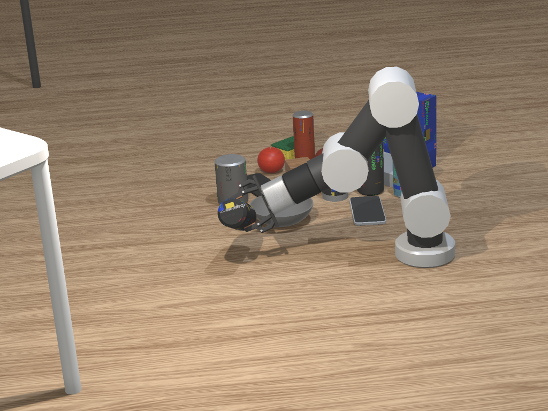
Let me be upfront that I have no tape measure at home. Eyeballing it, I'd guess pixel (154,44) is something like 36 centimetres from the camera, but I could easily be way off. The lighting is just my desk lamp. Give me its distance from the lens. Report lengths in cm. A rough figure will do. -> 406
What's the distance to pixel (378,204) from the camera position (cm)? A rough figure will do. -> 254
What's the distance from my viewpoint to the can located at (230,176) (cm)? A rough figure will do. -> 257
